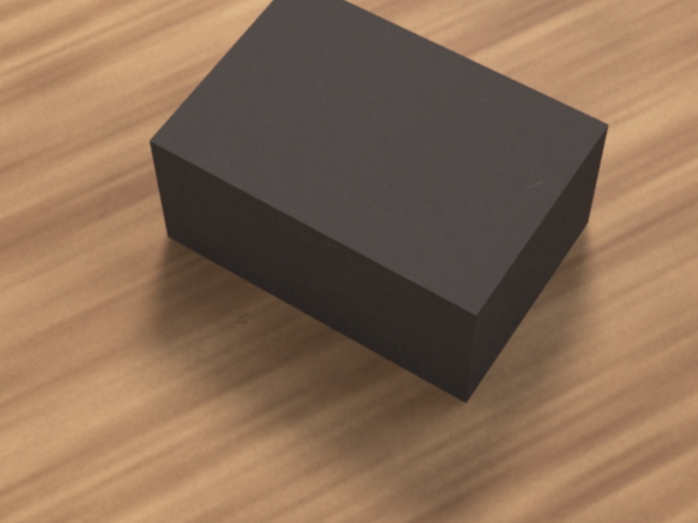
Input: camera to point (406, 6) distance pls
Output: 32.2 cm
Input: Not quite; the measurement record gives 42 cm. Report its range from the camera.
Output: 42 cm
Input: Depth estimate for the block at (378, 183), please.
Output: 34.2 cm
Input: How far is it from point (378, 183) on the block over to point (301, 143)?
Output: 2 cm
